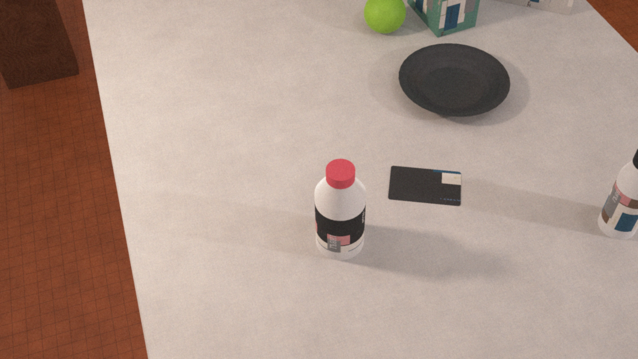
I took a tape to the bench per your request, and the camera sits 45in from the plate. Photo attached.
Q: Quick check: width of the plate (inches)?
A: Around 6.9in
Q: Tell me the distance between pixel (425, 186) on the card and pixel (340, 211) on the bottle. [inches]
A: Around 8in
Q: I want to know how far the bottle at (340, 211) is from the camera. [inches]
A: Around 33.3in
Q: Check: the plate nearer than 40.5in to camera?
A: No
